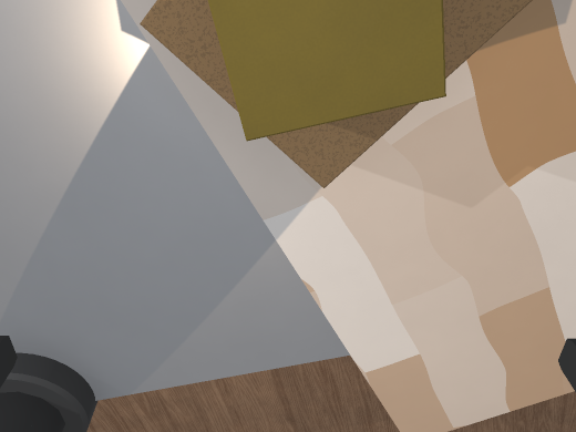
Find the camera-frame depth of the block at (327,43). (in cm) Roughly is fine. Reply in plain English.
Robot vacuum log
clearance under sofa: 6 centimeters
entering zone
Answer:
The depth of the block at (327,43) is 14 centimeters.
